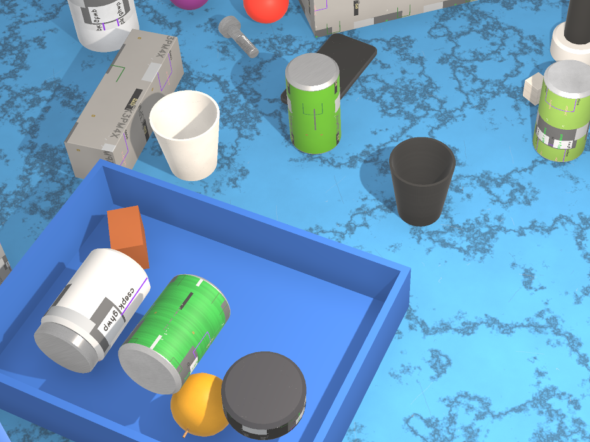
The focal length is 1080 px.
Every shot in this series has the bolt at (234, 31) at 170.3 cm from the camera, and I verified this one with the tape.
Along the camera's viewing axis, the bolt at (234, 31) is 170.3 cm out.
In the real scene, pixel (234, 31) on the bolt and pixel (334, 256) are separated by 50 cm, point to point.
